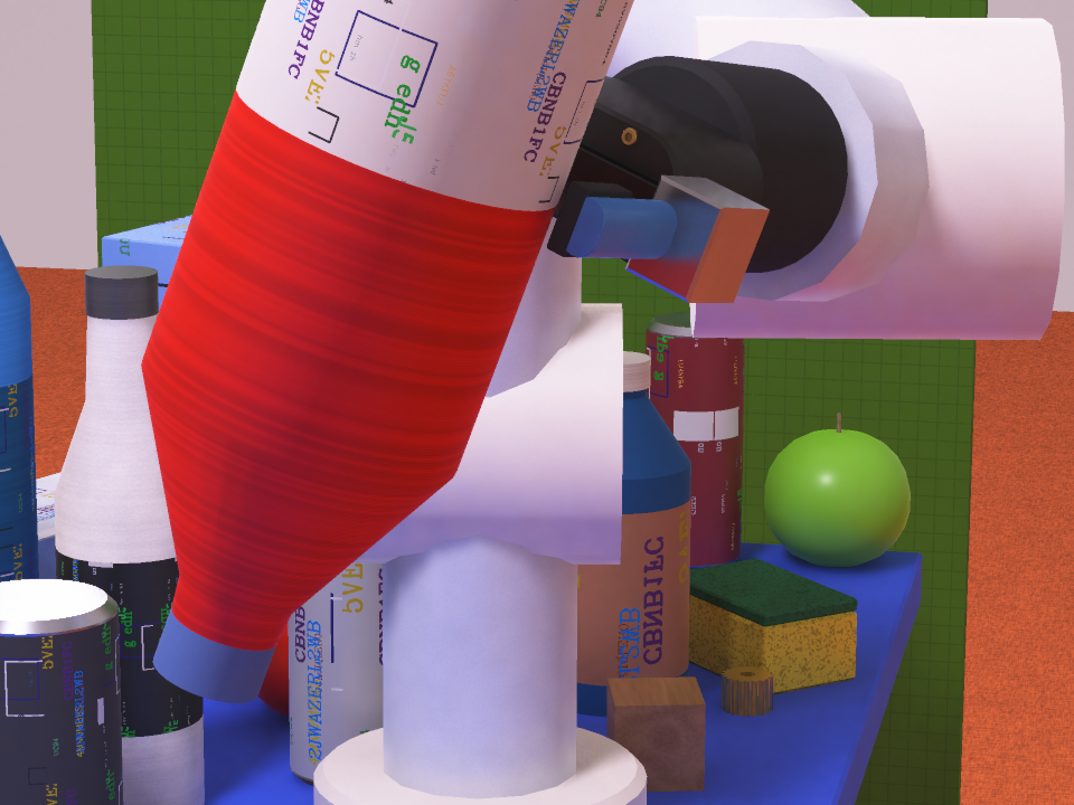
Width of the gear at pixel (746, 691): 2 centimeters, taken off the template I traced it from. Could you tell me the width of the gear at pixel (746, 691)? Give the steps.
Real size ≈ 2.0 cm (from the question)
So the width is 2.0 cm.
